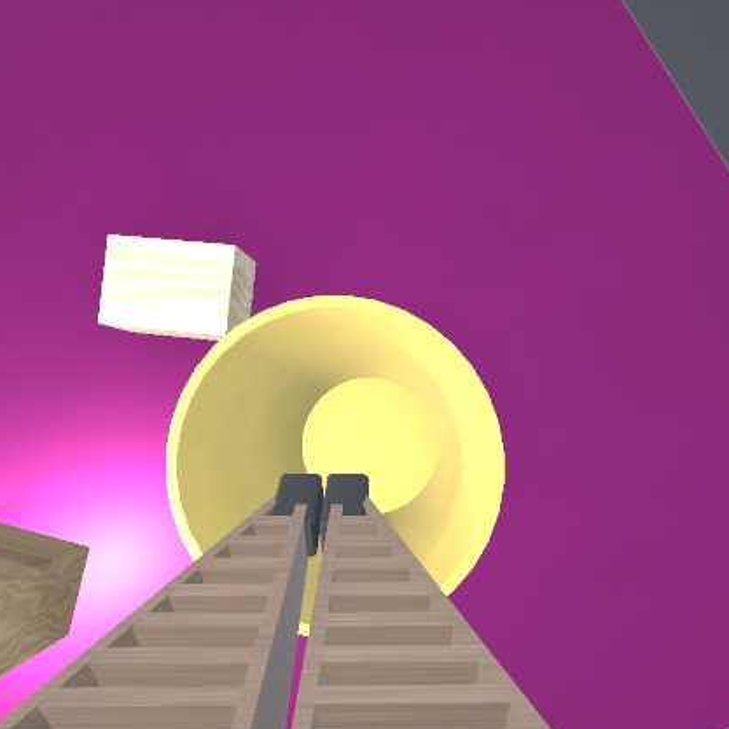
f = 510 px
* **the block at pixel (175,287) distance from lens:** 207 mm.
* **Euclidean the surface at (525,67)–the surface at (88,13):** 195 mm.
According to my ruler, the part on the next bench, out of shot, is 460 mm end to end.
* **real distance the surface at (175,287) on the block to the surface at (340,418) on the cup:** 82 mm.
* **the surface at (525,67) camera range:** 219 mm.
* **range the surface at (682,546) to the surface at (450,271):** 146 mm.
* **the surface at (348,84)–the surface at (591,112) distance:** 103 mm.
